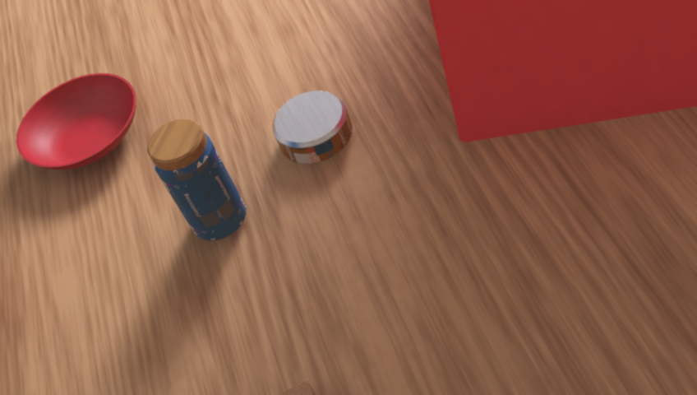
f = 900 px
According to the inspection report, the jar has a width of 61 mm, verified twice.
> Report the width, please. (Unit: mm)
61 mm
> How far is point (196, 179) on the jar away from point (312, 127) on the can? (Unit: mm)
158 mm
